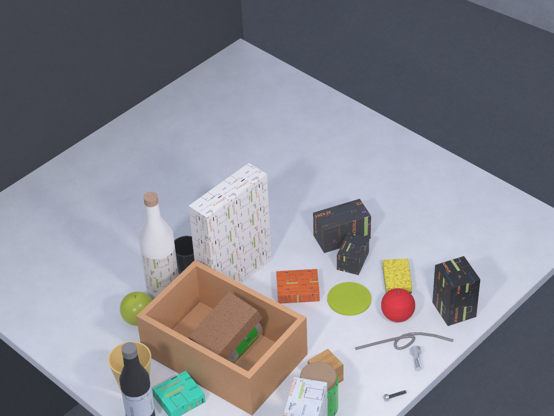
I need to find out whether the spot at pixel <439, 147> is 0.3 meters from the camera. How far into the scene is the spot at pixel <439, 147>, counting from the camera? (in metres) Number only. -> 3.3
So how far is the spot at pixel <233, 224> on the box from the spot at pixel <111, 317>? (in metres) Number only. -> 0.4
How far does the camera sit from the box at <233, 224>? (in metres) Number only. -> 2.8
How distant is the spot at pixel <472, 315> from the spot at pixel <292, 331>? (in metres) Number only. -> 0.4
